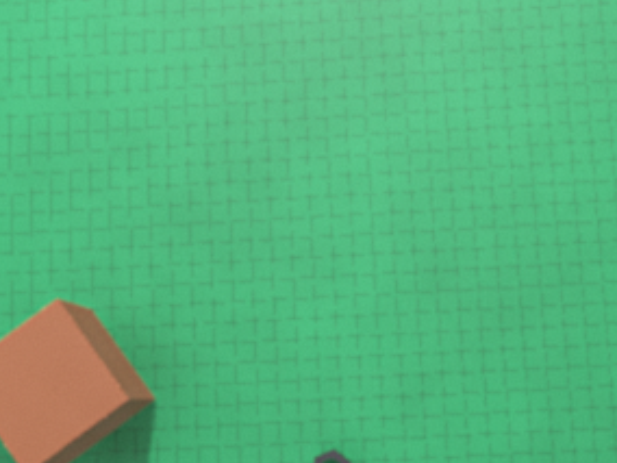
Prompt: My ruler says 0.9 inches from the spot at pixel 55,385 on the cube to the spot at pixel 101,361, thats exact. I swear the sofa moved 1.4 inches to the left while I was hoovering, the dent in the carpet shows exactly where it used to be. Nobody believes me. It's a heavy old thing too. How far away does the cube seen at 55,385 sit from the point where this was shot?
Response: 16.6 inches

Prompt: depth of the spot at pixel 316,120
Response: 19.5 inches

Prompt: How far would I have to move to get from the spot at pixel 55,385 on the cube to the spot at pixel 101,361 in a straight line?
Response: 0.9 inches

